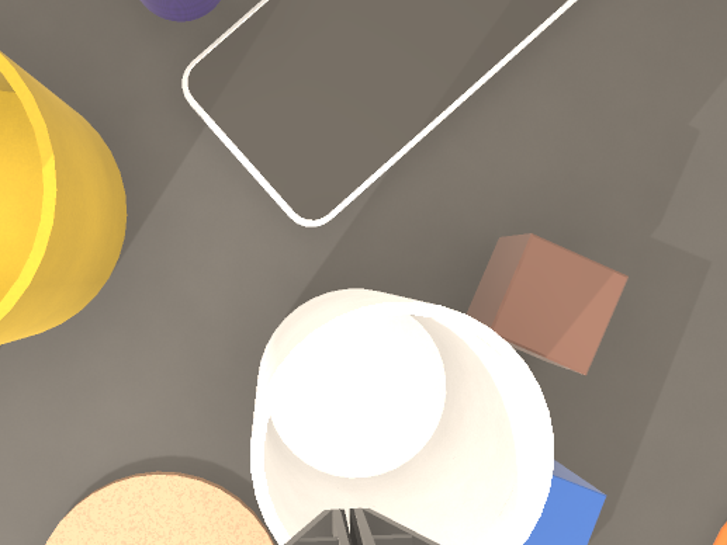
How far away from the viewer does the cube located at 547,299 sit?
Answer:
239 millimetres.
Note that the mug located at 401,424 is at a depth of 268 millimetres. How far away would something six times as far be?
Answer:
1608 millimetres.
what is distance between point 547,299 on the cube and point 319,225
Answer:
81 millimetres.
